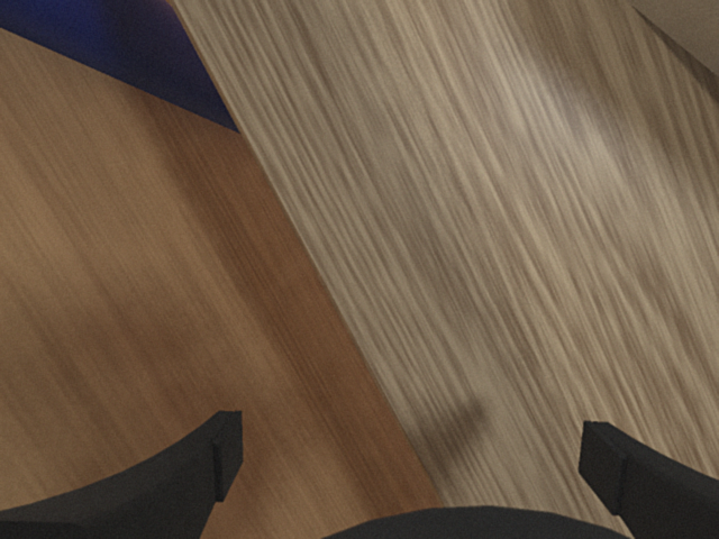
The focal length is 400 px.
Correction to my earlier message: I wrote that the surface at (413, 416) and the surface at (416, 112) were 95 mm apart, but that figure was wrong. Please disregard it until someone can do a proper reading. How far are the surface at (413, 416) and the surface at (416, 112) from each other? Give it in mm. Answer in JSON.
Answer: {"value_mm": 113}
